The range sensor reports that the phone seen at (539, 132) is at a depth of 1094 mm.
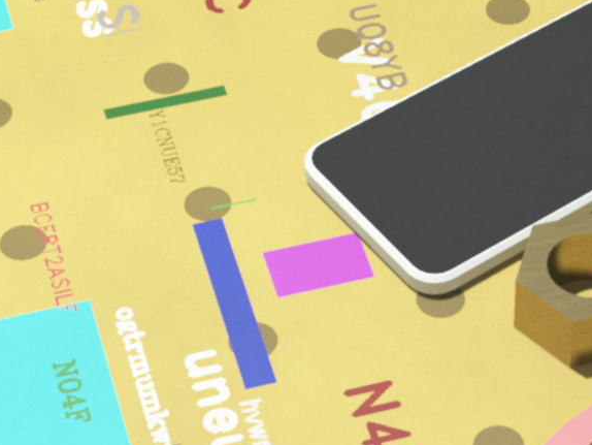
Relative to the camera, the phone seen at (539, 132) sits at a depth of 1094 mm.
